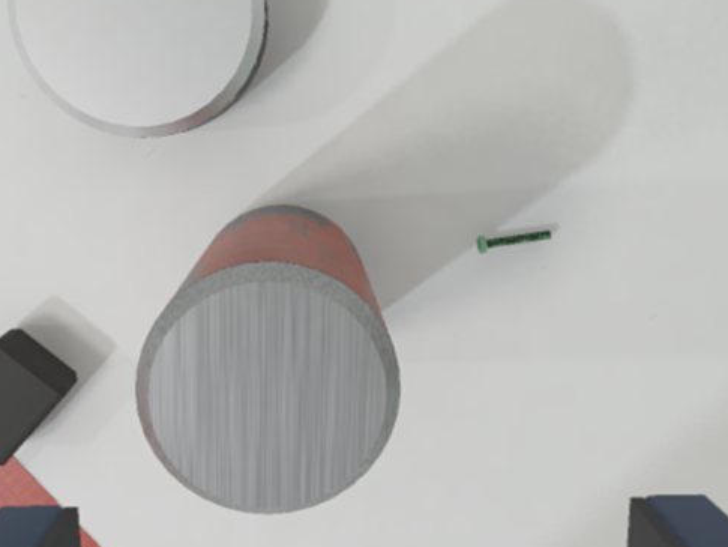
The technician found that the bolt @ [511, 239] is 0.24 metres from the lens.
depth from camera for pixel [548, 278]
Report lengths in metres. 0.248
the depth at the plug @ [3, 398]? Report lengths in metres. 0.224
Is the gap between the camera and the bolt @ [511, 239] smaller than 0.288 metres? yes
